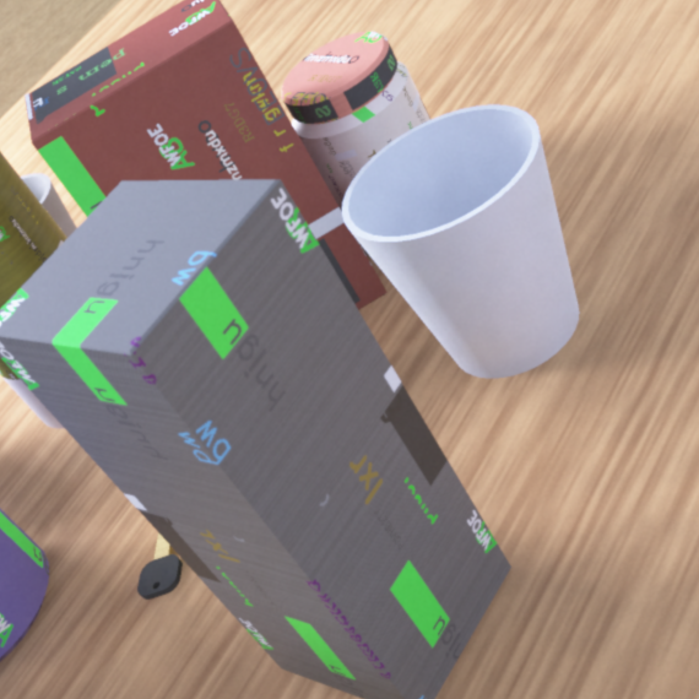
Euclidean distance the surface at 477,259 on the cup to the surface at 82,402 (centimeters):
18.7
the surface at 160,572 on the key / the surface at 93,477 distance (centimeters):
10.4
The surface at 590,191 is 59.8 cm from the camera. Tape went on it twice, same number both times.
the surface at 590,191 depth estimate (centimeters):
59.8
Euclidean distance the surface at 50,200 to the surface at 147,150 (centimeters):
18
